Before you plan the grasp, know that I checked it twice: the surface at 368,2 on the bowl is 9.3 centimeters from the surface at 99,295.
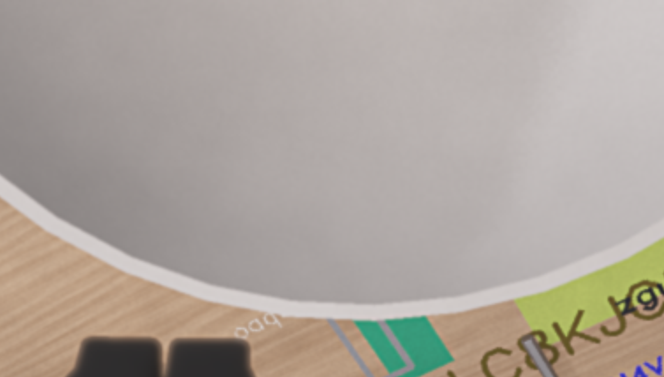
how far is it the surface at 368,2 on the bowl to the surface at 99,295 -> 9.3 centimeters
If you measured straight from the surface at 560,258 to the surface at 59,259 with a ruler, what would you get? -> 11.8 centimeters
